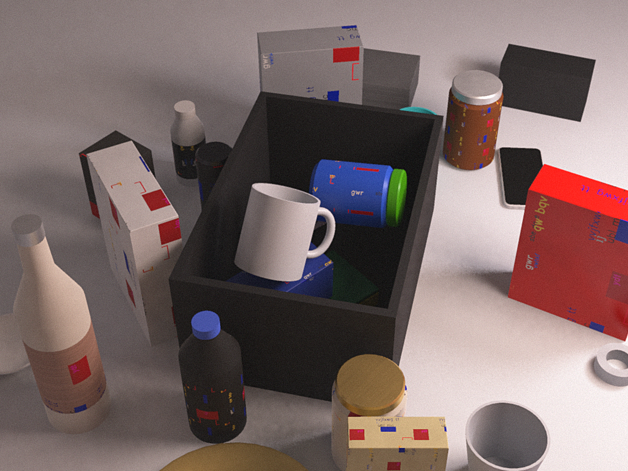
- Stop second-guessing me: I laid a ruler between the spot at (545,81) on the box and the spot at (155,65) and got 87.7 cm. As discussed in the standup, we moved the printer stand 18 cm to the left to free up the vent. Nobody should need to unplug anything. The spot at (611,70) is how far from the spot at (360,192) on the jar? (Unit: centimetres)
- 95.5 cm
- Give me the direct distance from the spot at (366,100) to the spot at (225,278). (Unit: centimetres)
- 59.9 cm
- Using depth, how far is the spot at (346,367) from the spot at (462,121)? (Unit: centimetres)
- 68.7 cm
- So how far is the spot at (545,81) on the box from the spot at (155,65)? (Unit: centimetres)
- 87.7 cm
